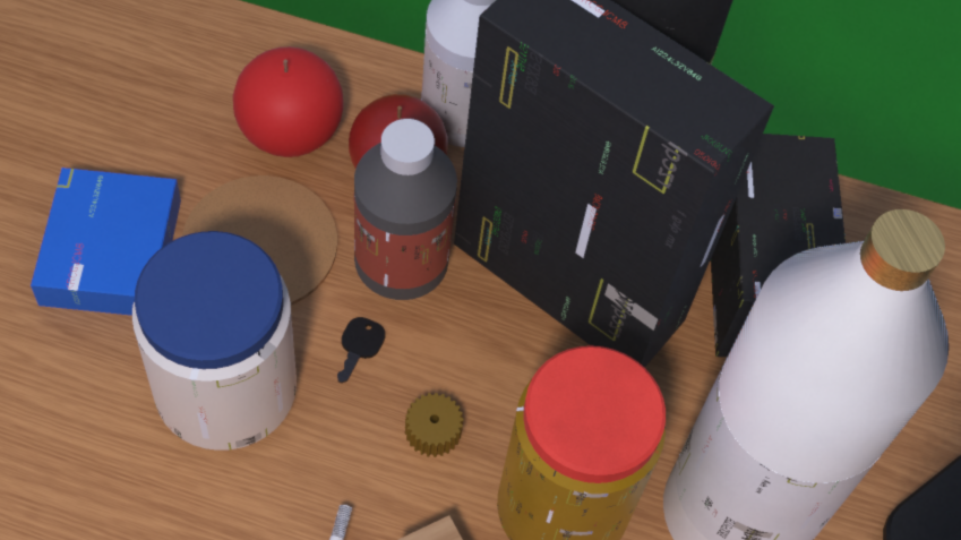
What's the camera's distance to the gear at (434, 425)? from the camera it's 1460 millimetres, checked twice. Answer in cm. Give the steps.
Distance ≈ 146.0 cm (from the question)
No estimate is needed, so the answer is 146.0 cm.
